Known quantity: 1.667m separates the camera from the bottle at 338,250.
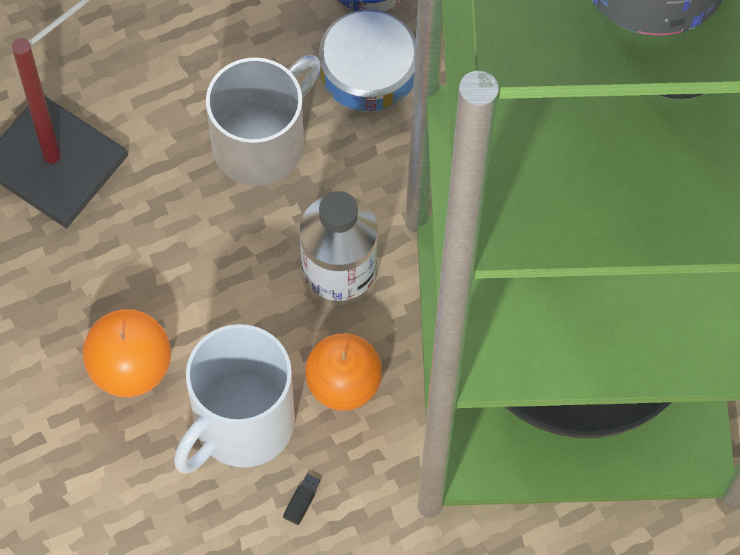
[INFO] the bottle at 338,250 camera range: 1.667m
